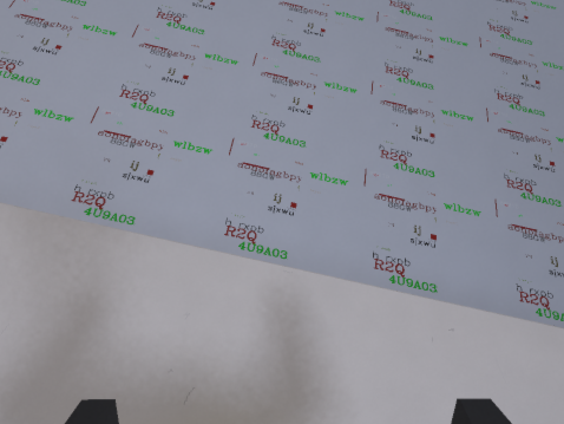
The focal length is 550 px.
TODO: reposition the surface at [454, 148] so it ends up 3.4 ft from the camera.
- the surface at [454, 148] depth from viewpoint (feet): 5.5
